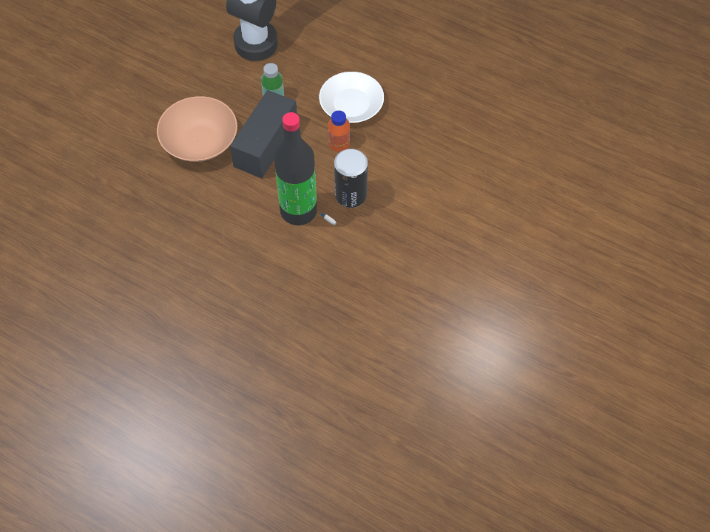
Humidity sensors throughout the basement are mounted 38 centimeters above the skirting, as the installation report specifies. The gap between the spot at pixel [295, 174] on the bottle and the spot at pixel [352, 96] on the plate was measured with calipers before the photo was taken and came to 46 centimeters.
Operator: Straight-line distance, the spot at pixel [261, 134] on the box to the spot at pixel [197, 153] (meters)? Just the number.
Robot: 0.19
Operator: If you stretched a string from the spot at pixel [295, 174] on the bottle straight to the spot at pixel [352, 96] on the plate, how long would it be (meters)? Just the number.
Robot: 0.46
